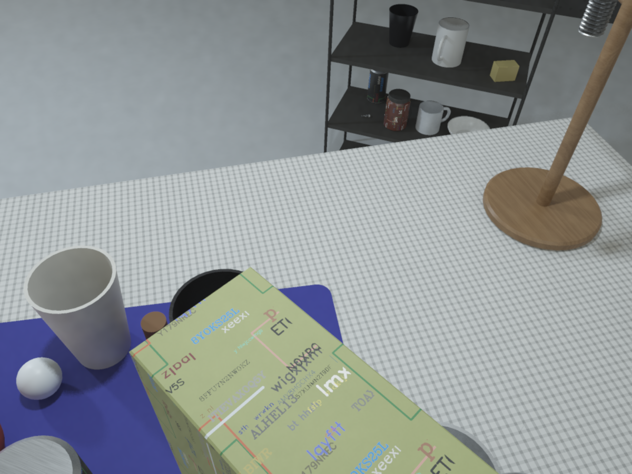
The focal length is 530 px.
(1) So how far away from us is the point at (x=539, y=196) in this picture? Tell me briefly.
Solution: About 672 mm from the camera.
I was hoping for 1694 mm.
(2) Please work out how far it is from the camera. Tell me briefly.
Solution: Its depth is about 672 mm.
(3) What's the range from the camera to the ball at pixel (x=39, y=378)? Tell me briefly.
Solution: Approximately 474 mm.
